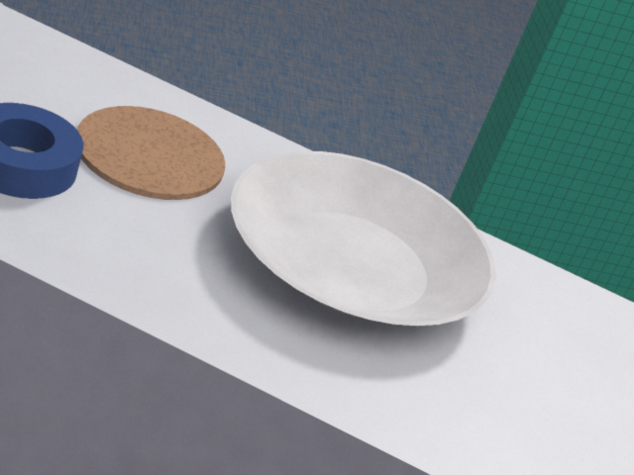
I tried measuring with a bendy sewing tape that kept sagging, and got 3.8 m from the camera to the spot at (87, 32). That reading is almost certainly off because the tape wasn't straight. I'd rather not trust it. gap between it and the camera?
3.053 m
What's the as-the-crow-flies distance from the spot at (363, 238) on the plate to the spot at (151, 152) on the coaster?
0.132 m
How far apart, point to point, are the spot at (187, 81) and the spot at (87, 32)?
0.262 m
